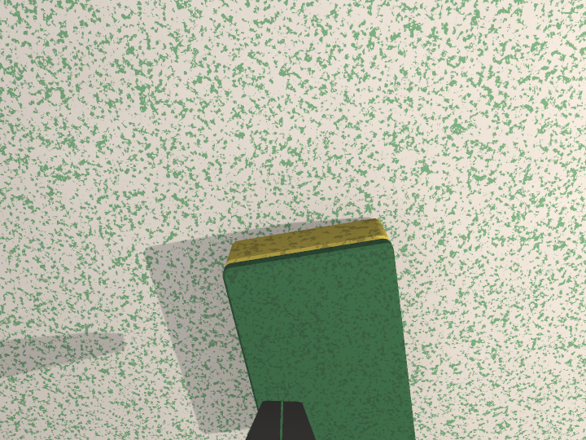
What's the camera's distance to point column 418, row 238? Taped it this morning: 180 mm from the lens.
180 mm
